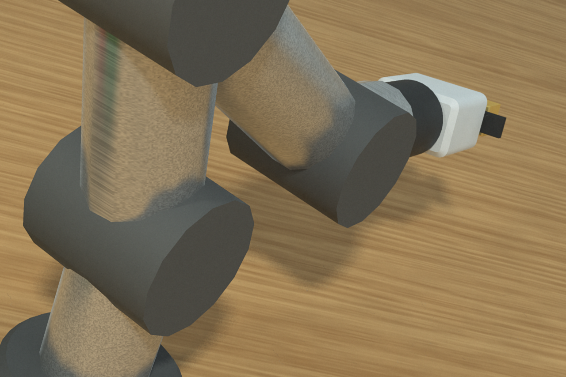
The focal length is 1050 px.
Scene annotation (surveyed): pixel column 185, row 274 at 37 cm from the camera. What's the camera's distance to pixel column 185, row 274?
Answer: 37 cm.
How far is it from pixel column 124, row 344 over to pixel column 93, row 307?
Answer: 1.9 cm.
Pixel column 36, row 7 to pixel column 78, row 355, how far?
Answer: 46.6 cm.
